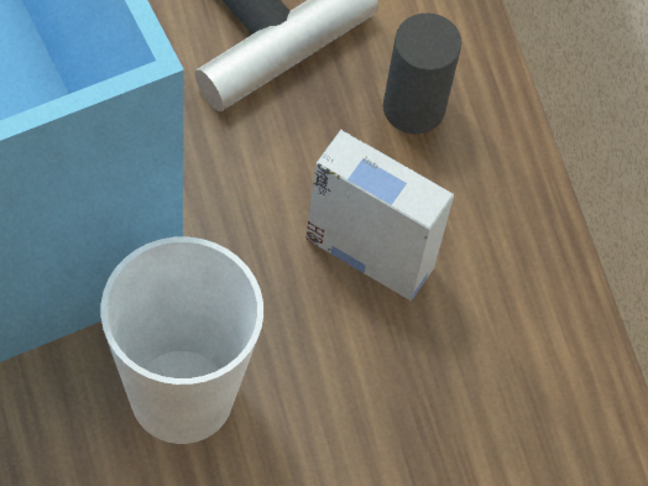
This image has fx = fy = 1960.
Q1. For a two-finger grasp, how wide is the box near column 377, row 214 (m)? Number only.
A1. 0.075

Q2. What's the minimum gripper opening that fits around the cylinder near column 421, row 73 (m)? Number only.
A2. 0.035

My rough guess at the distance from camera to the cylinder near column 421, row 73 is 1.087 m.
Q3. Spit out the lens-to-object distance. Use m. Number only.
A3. 1.048

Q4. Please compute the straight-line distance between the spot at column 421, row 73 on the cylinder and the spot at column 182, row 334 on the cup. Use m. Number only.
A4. 0.189

